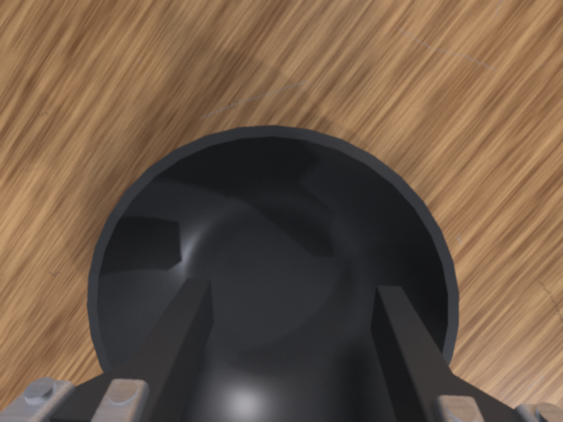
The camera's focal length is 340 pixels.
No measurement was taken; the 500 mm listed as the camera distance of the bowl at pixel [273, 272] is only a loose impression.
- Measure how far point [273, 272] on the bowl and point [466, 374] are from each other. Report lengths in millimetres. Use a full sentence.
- Measured in 3D, the distance from point [273, 272] on the bowl to point [466, 374] is 82 mm.
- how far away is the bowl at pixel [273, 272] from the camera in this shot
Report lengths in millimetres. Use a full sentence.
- The bowl at pixel [273, 272] has a depth from the camera of 121 mm.
